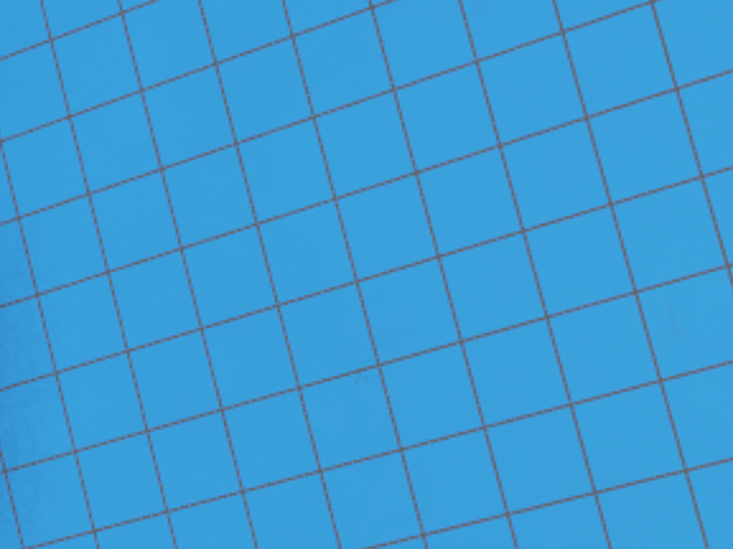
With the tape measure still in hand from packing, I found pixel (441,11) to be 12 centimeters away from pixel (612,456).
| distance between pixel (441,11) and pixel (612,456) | 12 centimeters |
